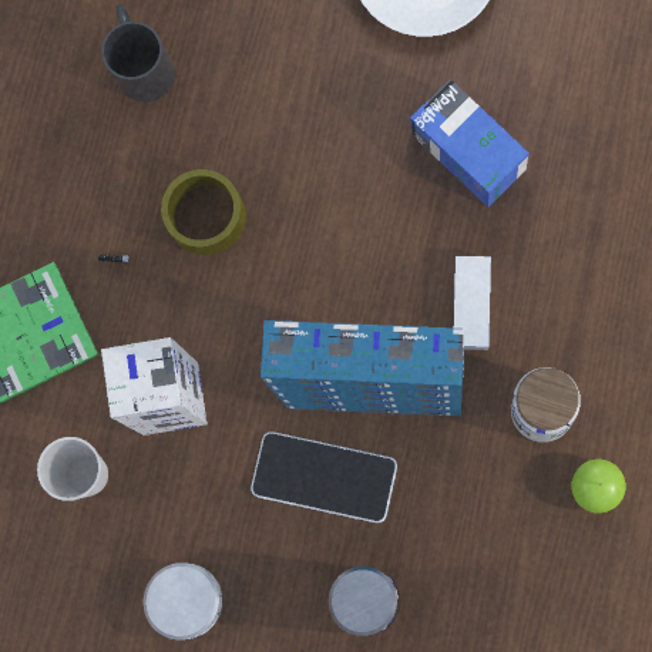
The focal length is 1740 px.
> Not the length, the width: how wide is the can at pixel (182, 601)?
Around 0.09 metres.
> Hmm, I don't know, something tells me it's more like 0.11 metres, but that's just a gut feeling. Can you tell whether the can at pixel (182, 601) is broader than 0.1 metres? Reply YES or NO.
NO.
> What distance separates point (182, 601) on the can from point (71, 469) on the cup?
Around 0.21 metres.
